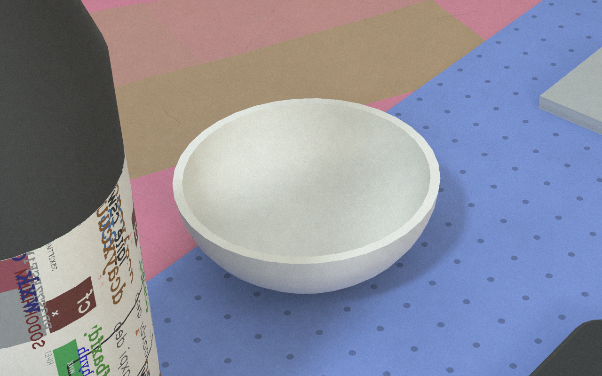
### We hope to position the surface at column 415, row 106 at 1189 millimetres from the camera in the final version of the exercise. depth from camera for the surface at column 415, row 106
It's roughly 453 millimetres from the lens.

